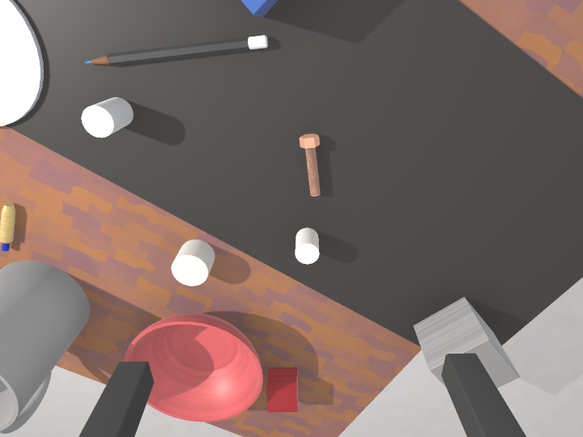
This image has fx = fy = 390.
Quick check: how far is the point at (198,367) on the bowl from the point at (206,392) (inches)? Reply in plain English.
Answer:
Straight line: 1 inch.
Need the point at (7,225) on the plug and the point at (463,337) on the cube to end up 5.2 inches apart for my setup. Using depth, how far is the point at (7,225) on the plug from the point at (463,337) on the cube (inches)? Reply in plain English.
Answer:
Roughly 15.1 inches.
